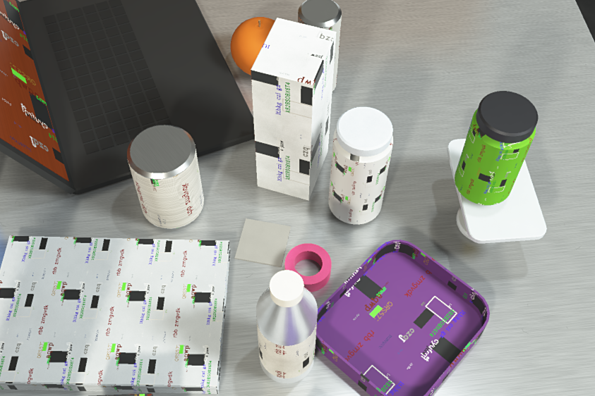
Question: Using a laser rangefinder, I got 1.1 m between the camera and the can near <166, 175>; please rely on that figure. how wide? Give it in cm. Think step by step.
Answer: Depth ≈ 110.0 cm (given)
Edge pixels: (135, 185), (198, 167)
Apparent span = √((198 − 135)² + (185 − 167)²) = 66 px
Focal length ≈ 760 px
Real span = depth × apparent span / focal length = 110.0 × 66 / 760 = 9.6 cm
